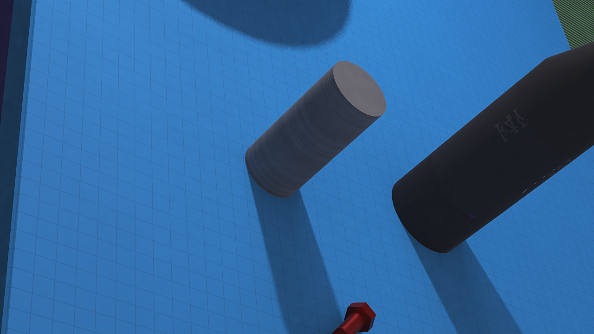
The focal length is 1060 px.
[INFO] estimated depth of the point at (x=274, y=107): 68.8 centimetres
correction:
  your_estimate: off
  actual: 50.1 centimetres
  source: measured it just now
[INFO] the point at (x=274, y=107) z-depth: 50.1 centimetres
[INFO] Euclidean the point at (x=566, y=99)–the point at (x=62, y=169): 21.5 centimetres
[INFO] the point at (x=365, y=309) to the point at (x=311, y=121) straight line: 8.1 centimetres
